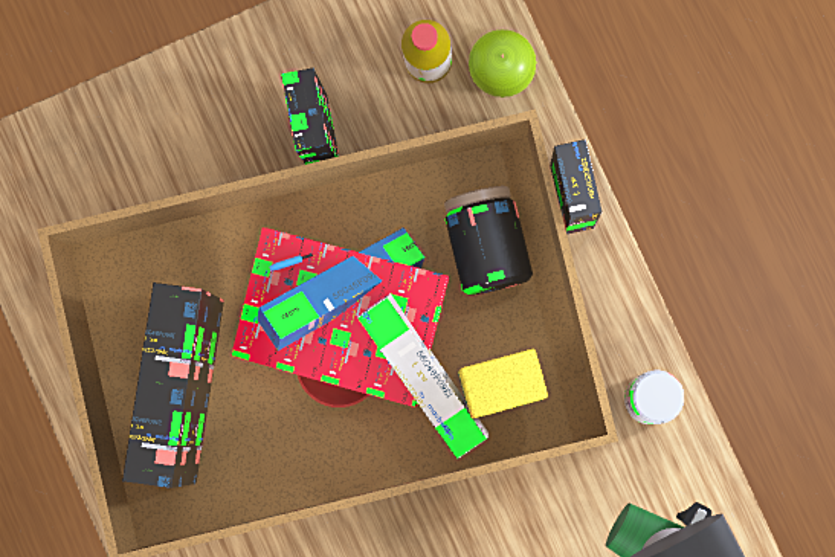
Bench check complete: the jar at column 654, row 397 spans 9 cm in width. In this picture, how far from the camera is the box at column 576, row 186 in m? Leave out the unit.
2.69
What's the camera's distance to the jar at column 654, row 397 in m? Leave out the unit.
2.72
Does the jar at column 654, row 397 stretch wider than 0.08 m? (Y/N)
Y
